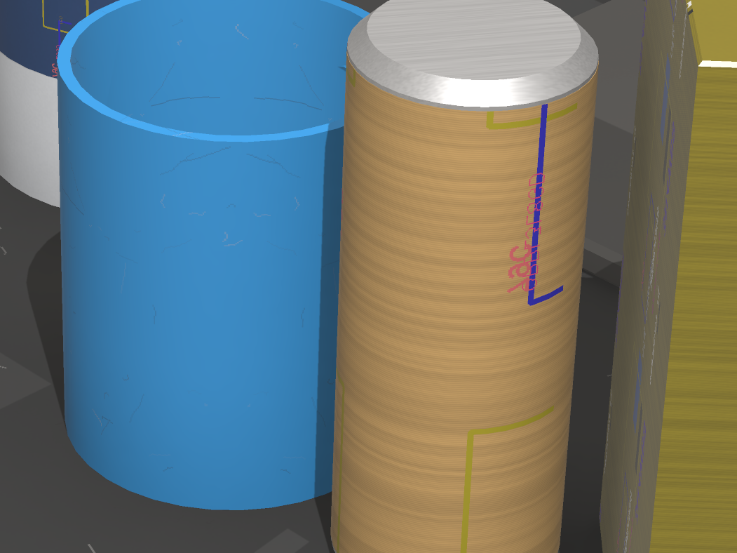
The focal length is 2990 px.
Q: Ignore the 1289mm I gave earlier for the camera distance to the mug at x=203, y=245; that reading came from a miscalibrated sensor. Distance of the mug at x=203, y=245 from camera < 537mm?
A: No.
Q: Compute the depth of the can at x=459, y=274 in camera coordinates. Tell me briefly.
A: Measured from the camera, the can at x=459, y=274 is 627mm away.
